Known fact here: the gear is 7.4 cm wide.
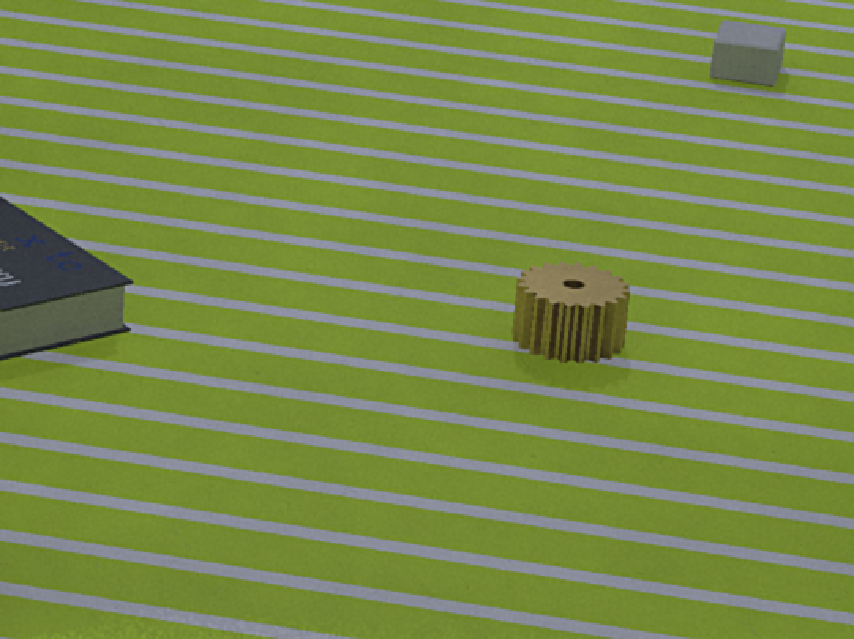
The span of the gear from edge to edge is 7.4 cm.
